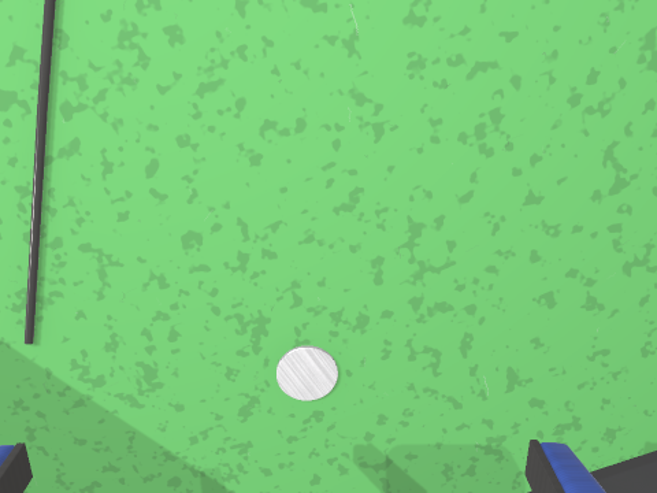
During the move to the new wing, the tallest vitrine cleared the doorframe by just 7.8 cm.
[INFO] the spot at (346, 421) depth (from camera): 25.6 cm.
